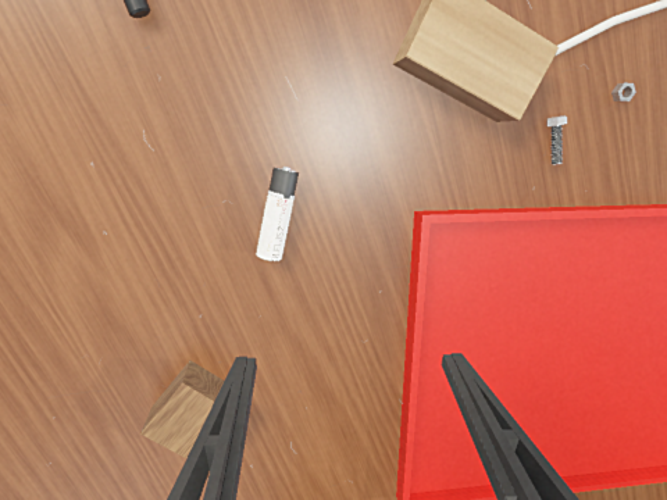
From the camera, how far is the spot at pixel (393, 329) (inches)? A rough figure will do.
10
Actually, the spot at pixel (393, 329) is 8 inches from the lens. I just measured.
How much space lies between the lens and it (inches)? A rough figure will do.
8
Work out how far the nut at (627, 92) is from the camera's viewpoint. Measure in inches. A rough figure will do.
7
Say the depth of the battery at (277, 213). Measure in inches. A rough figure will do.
7
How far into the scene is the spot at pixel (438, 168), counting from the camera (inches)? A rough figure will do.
7
